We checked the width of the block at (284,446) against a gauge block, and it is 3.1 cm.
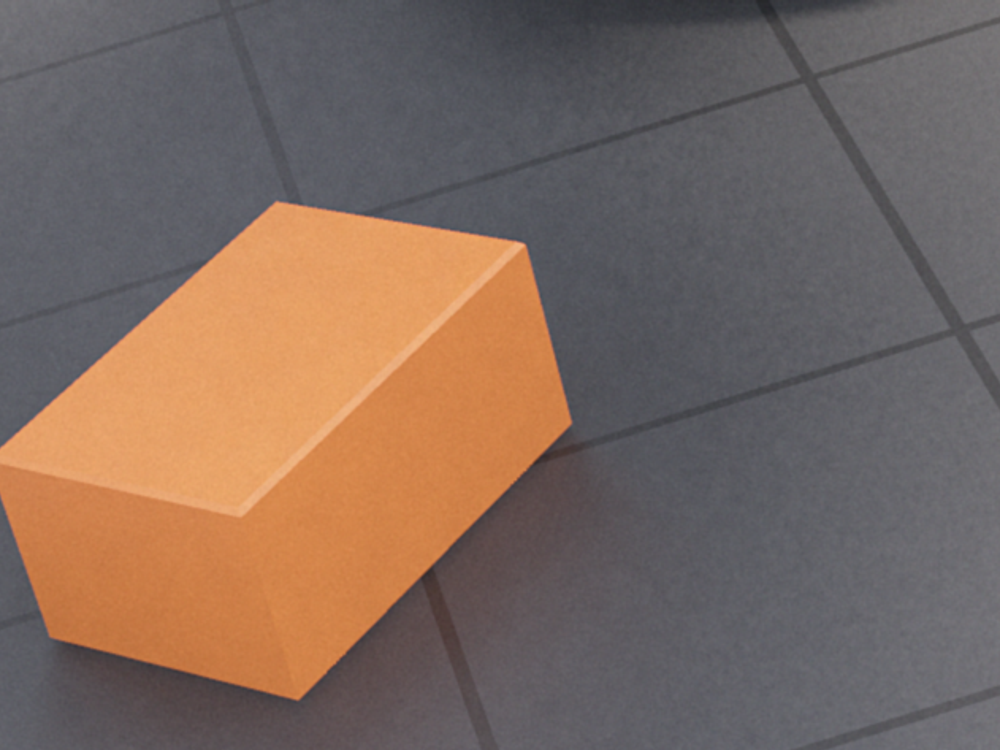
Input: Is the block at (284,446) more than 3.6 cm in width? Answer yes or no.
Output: no
